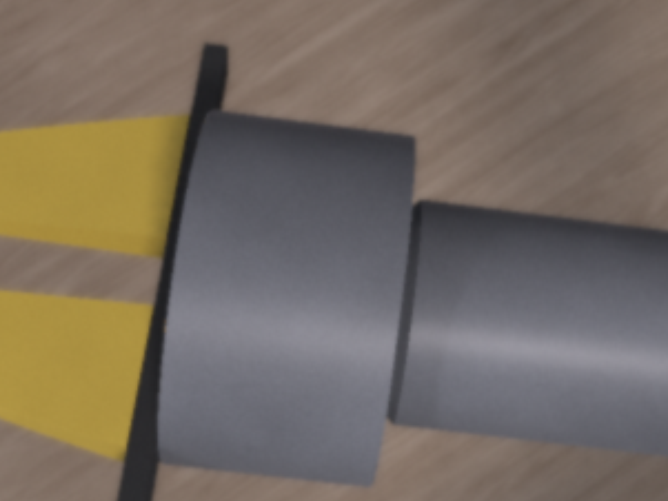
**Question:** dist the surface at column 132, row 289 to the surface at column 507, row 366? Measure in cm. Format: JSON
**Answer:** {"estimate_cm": 102.5}

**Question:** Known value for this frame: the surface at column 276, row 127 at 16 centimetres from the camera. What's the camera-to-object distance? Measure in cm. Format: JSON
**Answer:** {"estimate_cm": 16}

